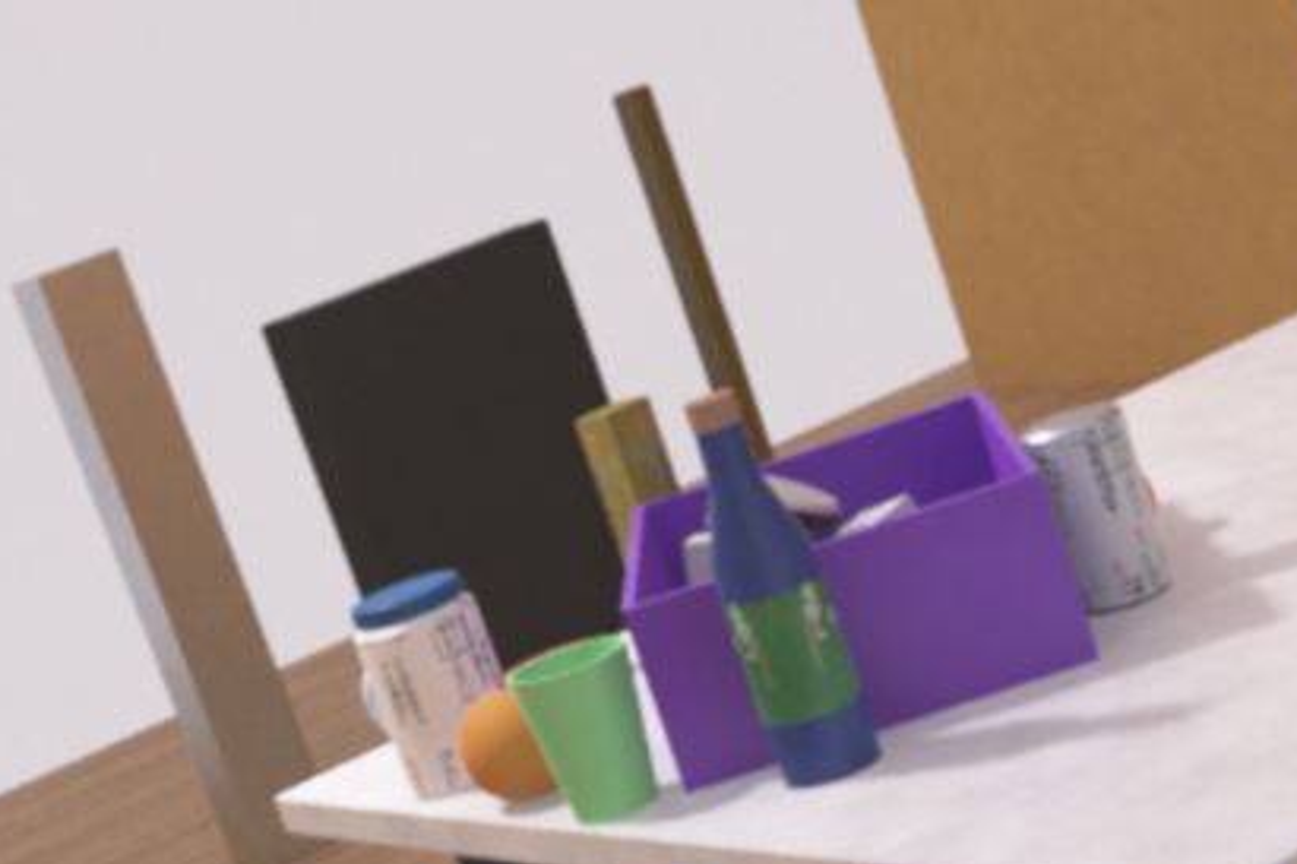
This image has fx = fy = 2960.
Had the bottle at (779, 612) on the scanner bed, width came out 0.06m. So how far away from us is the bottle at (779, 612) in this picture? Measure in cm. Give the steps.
Actual size = 6.0 cm (your figure)
Opposite edges: (726, 603), (821, 571)
Apparent size = sqrt((821 - 726)^2 + (603 - 571)^2) = 100 px
Depth = focal length * actual size / apparent size = 2960 * 6.0 / 100 = 177.6 cm
